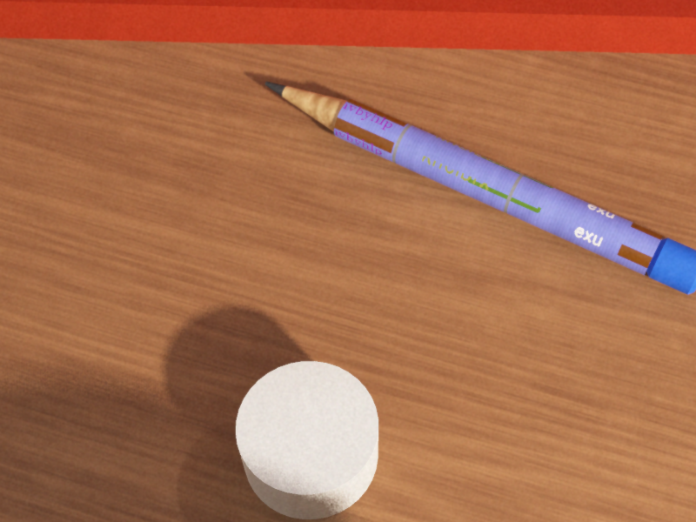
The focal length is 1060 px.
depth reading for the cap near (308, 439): 183 mm
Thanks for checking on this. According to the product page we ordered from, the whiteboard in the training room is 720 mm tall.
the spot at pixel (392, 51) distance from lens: 246 mm
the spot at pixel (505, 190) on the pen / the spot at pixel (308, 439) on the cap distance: 69 mm
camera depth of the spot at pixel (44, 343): 209 mm
